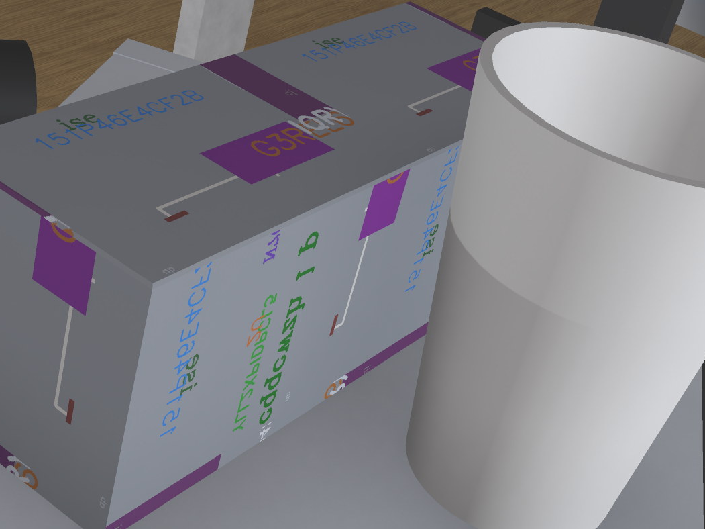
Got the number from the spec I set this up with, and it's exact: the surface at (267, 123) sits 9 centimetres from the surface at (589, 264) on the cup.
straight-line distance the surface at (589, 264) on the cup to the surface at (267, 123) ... 9 centimetres.
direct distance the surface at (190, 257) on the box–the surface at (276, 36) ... 379 centimetres.
